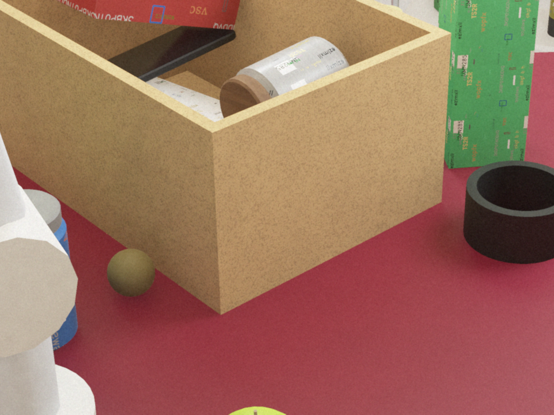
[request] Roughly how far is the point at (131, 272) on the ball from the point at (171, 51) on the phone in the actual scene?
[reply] I'd say 29 centimeters.
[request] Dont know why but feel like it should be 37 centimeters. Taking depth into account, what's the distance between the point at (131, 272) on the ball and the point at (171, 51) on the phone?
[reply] The distance is about 29 centimeters.
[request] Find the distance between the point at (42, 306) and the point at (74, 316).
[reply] About 20.4 centimeters apart.
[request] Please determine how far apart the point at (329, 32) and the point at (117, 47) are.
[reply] 25.4 centimeters or so.
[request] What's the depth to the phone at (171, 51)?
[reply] About 131.6 centimeters.
